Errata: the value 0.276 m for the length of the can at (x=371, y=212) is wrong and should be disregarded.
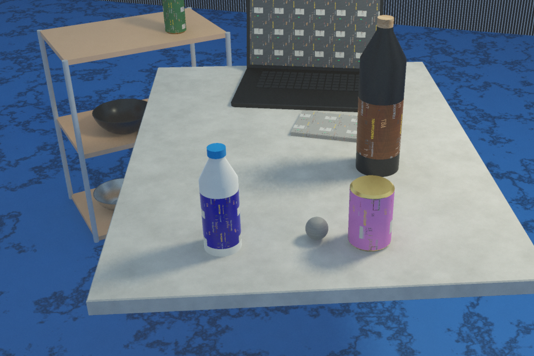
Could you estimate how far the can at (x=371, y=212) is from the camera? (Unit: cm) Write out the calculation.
Actual size: about 12.6 cm
Endpoints: (369, 251), (372, 175)
Size in the image = sqrt((372 - 369)^2 + (251 - 175)^2) = 76 px
Focal length: about 710 px
Distance = focal length * actual size / size in the image = 710 * 12.6 / 76 = 117.7 cm
